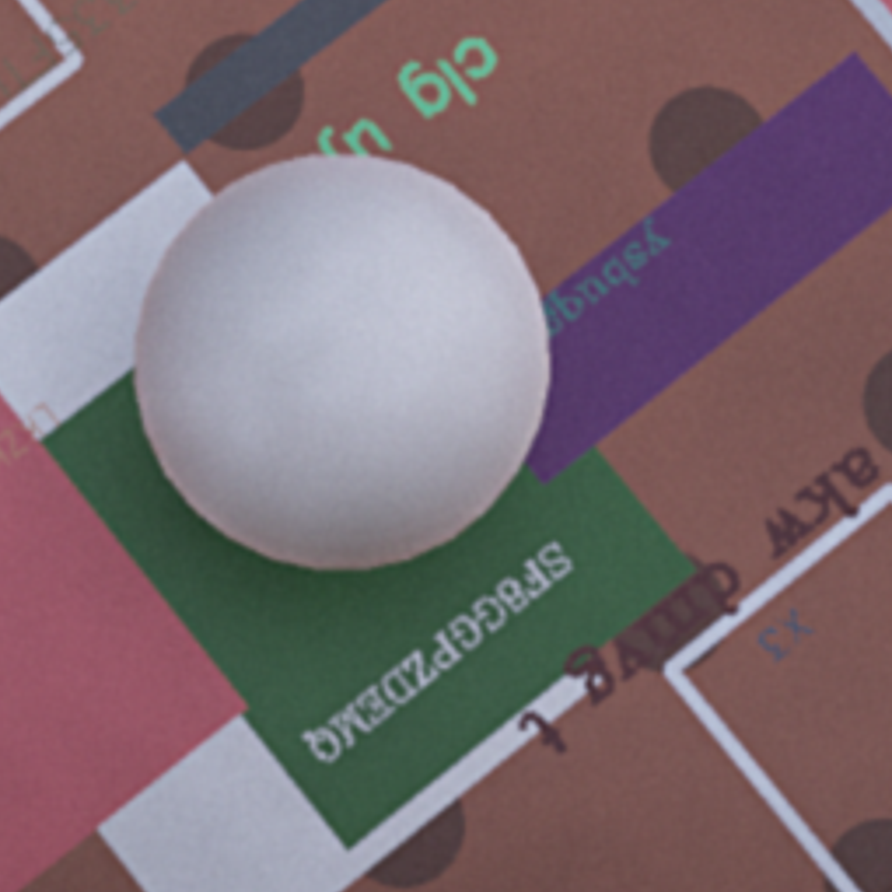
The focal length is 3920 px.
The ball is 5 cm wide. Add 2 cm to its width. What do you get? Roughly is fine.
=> 7 cm
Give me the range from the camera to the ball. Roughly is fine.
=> 46 cm
